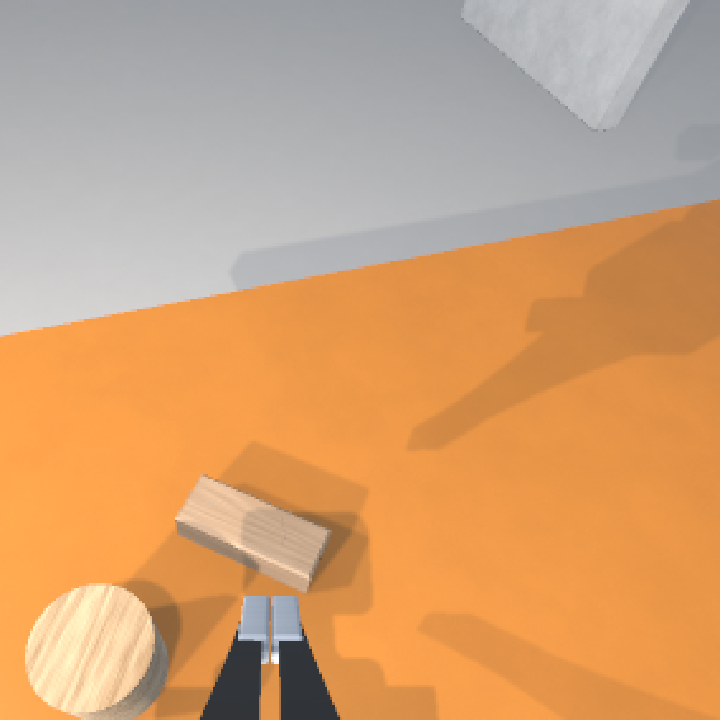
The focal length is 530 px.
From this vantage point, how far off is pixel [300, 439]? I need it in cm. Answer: 25.9 cm.
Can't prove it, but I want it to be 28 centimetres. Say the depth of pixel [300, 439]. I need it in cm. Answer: 25.9 cm.
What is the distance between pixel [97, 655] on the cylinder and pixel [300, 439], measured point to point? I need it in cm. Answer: 13.9 cm.
